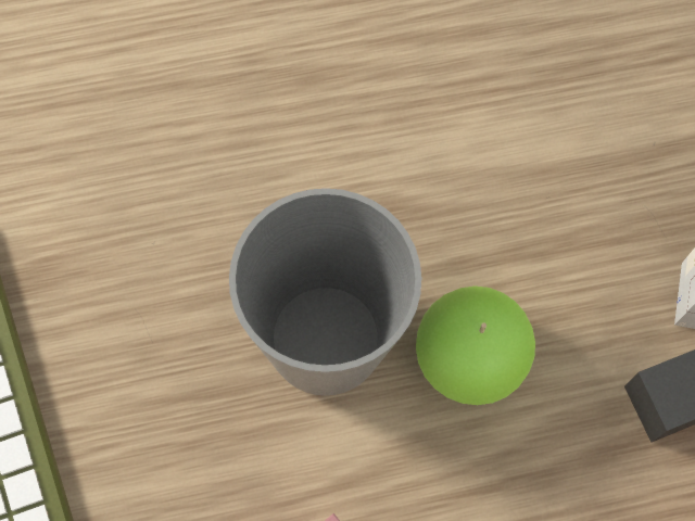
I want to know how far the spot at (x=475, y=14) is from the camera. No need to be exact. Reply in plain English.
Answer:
I'd say 75 cm.
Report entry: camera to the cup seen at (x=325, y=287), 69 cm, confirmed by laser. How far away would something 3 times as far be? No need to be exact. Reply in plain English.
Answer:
That comes to 207 cm.
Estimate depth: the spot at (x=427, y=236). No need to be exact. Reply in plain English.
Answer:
71 cm from the camera.
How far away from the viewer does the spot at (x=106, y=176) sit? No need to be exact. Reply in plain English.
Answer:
That's 71 cm.
